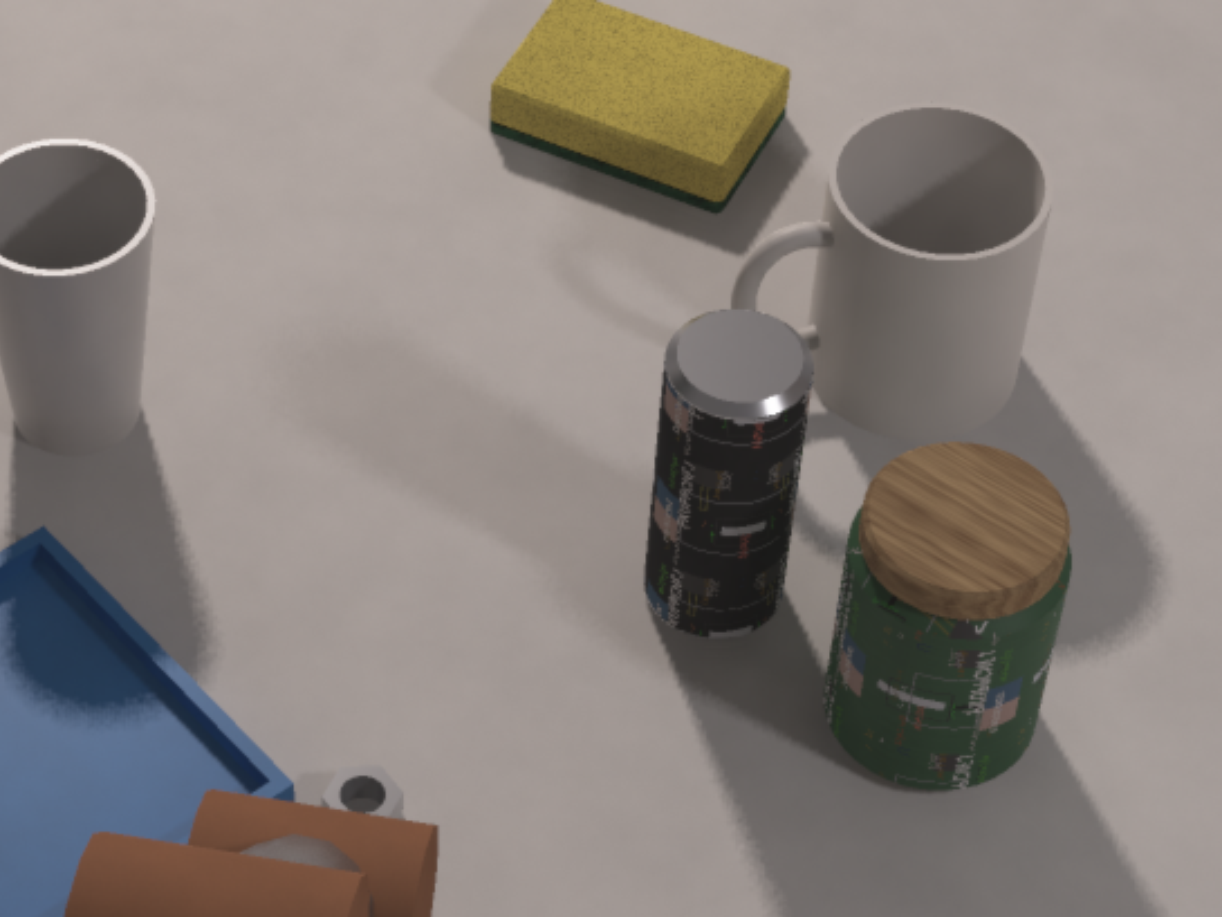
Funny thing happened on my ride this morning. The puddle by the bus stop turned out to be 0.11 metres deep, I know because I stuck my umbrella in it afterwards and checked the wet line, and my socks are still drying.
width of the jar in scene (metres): 0.08
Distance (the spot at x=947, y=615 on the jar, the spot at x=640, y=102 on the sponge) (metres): 0.35
